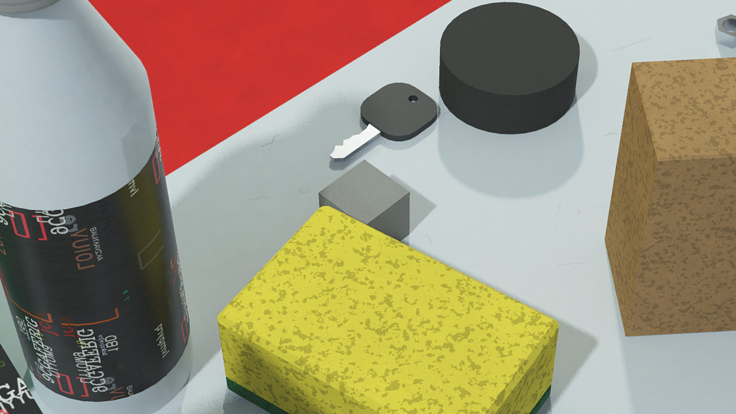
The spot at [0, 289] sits 0.554m from the camera.
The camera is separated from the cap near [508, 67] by 0.598m.
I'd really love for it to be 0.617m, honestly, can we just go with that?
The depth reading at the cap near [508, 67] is 0.598m.
